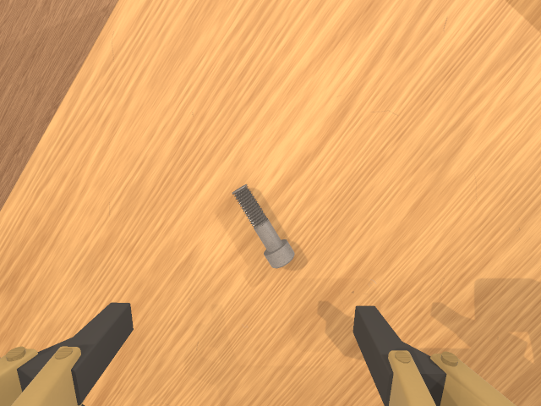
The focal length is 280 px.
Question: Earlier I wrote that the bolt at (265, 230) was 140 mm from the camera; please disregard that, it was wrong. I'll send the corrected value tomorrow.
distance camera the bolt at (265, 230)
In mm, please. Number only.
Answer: 240

